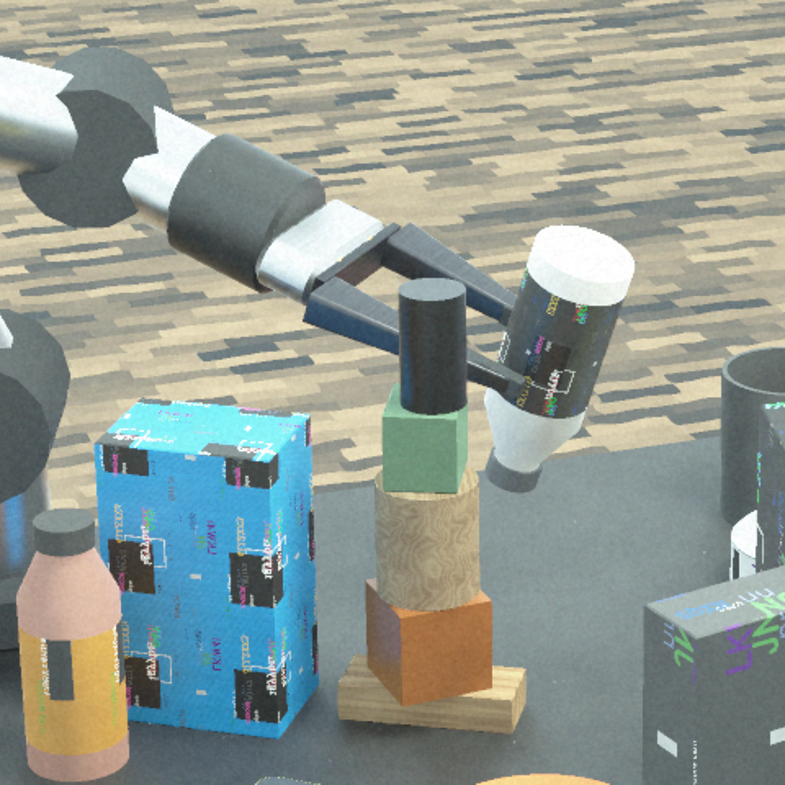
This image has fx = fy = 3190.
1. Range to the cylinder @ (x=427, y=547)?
about 1.6 m
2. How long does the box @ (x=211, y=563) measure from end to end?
about 0.17 m
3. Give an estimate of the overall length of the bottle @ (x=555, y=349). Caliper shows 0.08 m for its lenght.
0.08 m
